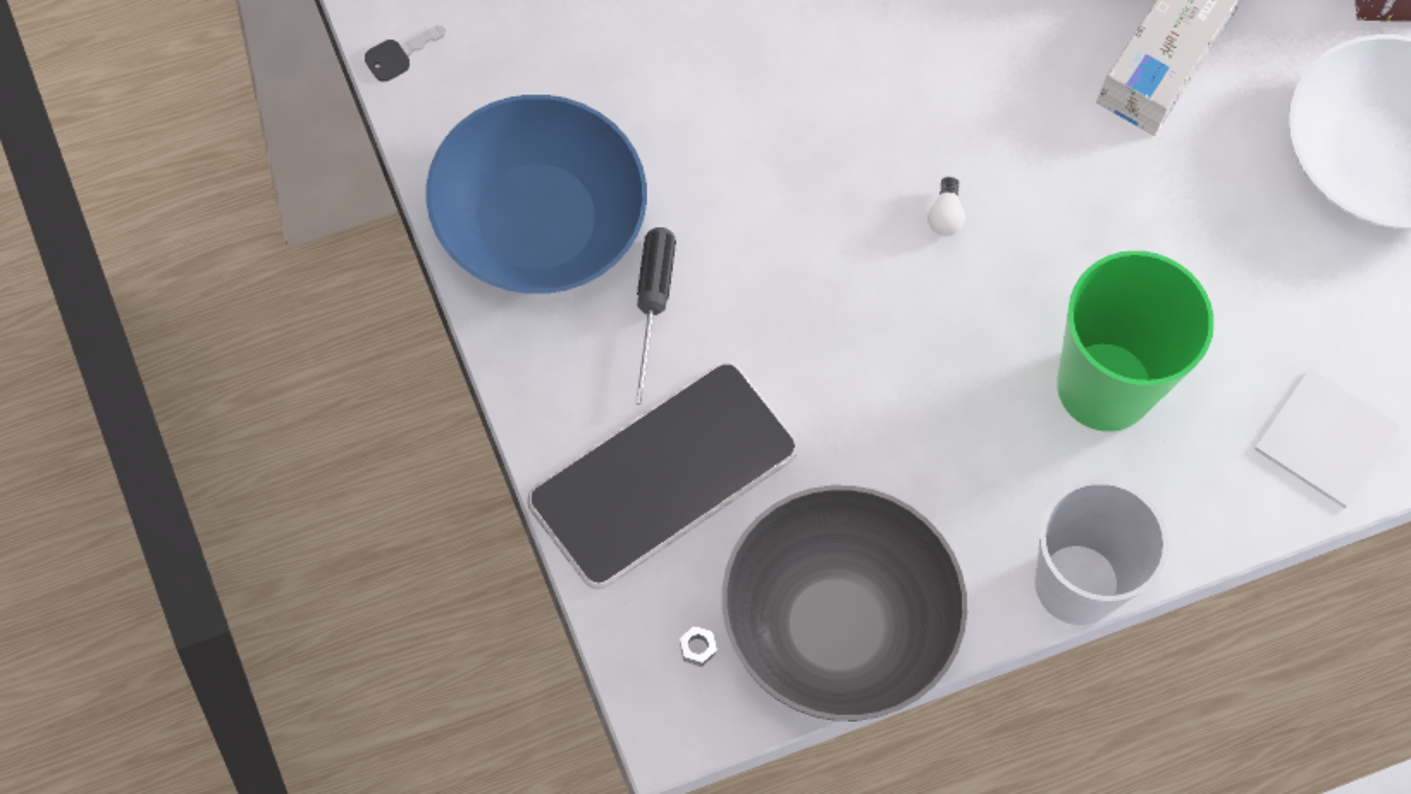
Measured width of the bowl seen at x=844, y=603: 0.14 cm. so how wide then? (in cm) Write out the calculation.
0.14 cm can't be right, so I'll go by the picture.
Distance ≈ 157.5 cm
Edge pixels: (723, 603), (966, 603)
Apparent size = 966 - 723 = 243 px
Focal length ≈ 2730 px
Physical size = distance × apparent size / focal length = 157.5 × 243 / 2730 = 14.0 cm
